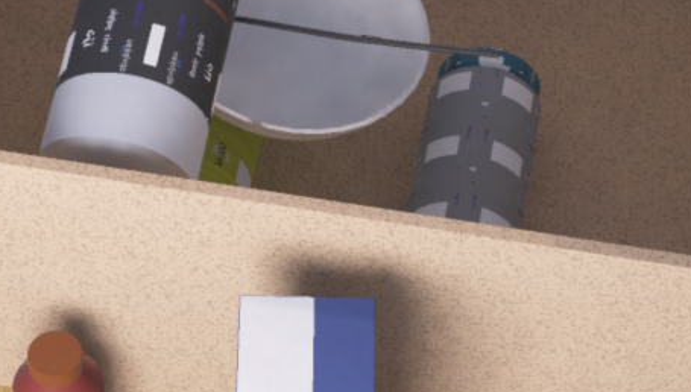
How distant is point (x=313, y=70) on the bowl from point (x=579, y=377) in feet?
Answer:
0.9 feet
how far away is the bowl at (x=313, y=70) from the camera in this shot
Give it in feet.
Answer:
5.3 feet
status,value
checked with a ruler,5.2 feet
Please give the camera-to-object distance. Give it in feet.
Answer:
5.2 feet
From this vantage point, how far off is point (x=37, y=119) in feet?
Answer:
5.4 feet
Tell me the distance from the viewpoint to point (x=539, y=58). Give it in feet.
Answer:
5.6 feet
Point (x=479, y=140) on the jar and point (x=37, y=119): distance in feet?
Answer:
0.9 feet
